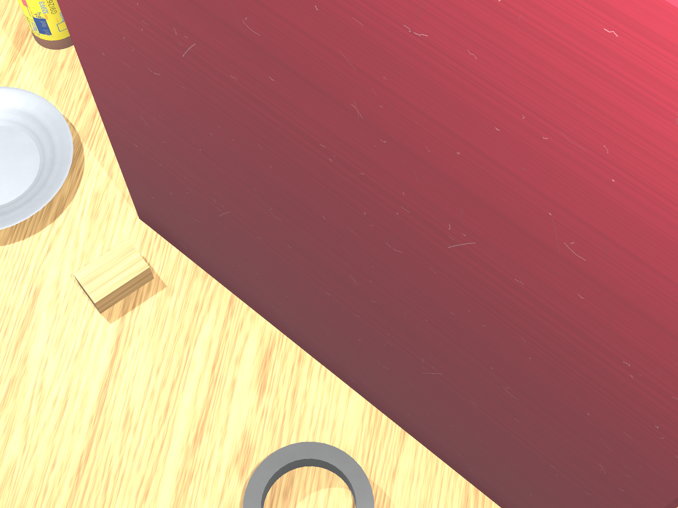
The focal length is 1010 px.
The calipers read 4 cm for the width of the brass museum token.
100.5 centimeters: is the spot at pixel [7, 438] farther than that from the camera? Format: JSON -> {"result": false}
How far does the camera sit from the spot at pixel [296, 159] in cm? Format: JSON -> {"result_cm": 59.4}
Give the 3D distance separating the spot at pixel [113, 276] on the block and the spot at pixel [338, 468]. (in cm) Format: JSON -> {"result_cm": 26.3}
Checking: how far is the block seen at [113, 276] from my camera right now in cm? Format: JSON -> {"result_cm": 89.5}
